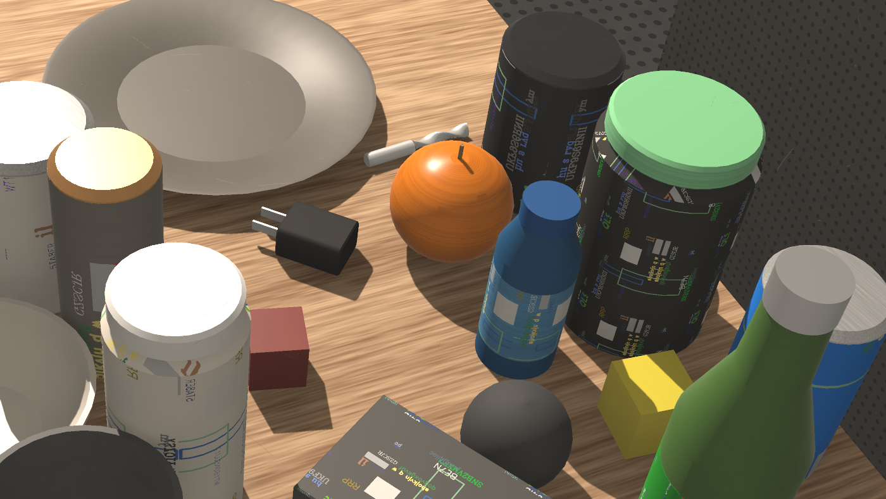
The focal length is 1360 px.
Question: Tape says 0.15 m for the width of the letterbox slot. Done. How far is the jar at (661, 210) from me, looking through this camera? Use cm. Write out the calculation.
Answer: True size ≈ 16.2 cm
Endpoints: (601, 349), (706, 77)
Size in pixels = sqrt((706 - 601)^2 + (349 - 77)^2) = 292 px
Distance from the camera = focal length * true size / size in pixels = 1360 * 16.2 / 292 = 75.5 cm
